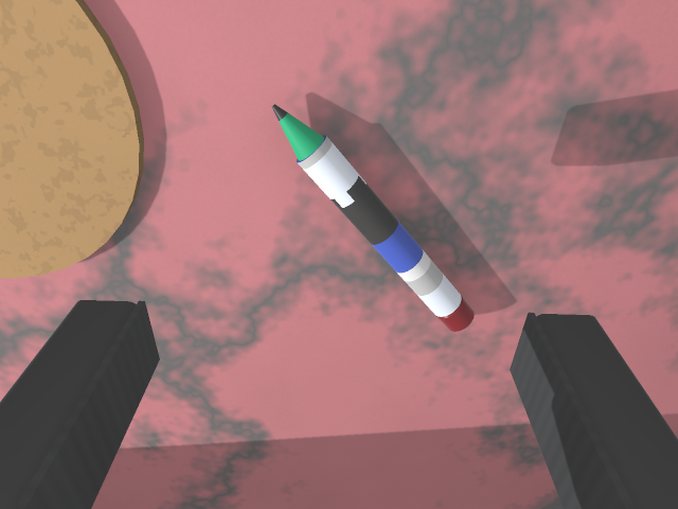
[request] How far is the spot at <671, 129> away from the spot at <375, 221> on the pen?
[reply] 8.7 cm
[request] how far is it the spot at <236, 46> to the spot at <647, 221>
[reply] 13.3 cm
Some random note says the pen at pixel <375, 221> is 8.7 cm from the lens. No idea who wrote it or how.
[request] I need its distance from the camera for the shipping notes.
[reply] 13.2 cm
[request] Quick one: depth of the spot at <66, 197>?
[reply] 13.2 cm
